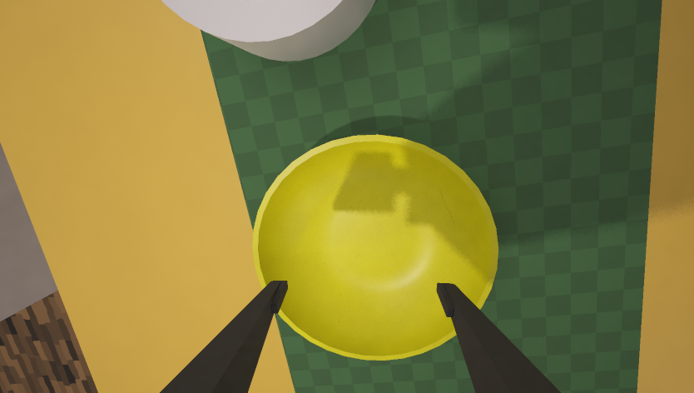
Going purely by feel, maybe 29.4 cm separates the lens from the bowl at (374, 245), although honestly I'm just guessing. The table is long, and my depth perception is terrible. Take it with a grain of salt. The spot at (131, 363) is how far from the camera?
24.2 cm.
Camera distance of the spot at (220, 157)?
19.1 cm.
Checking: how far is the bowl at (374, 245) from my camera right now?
19 cm.
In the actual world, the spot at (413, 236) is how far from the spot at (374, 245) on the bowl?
2.4 cm.
